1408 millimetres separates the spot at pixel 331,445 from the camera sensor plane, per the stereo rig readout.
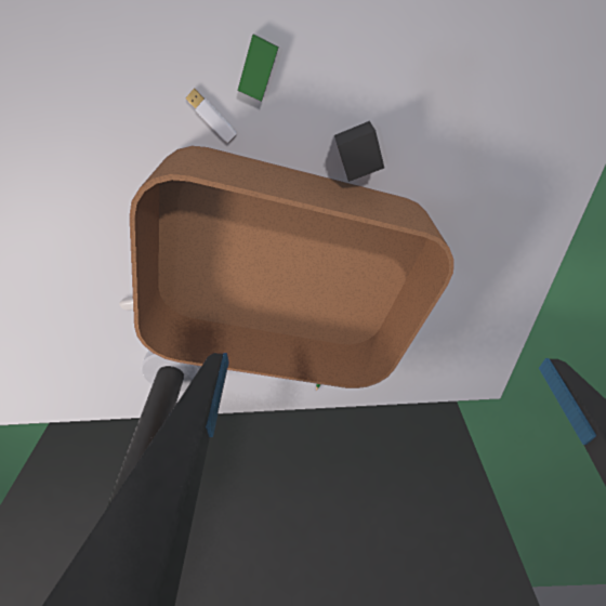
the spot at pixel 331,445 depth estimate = 1408 millimetres
